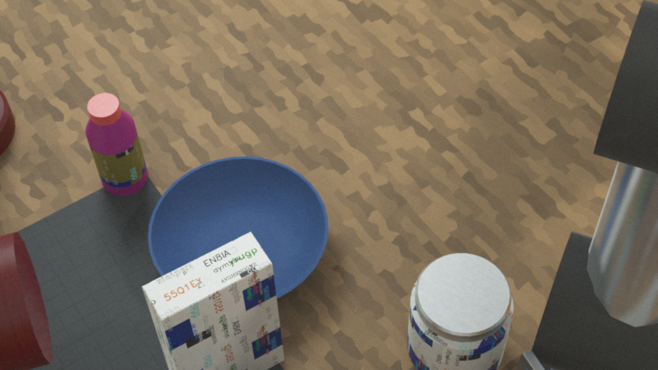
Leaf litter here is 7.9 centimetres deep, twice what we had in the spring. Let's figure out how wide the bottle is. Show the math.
Depth: about 105.6 cm
Edges: (91, 151), (138, 136)
Size in pixels = sqrt((138 - 91)^2 + (151 - 136)^2) = 49 px
Focal length: about 1070 px
Physical size = depth * size in pixels / focal length = 105.6 * 49 / 1070 = 4.8 cm
